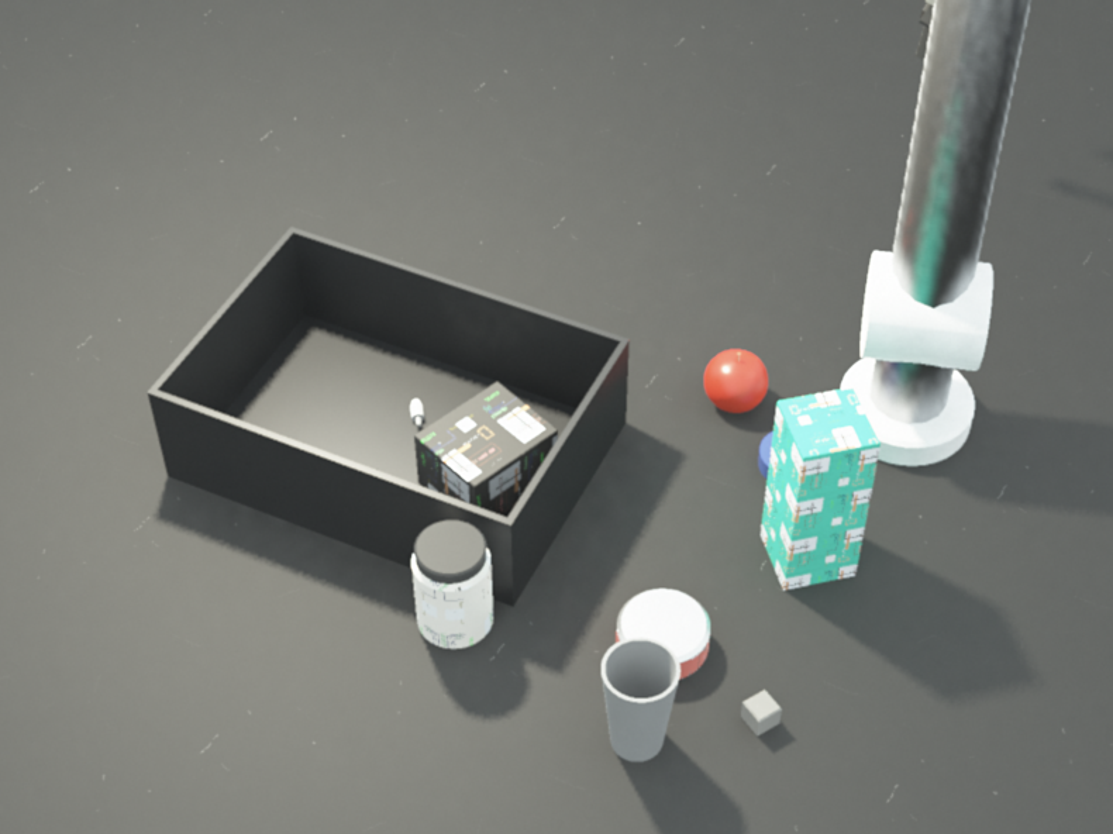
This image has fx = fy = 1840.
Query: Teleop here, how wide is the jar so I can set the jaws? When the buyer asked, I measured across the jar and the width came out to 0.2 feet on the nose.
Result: 0.2 feet.
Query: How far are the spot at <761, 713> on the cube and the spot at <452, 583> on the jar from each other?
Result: Roughly 0.9 feet.
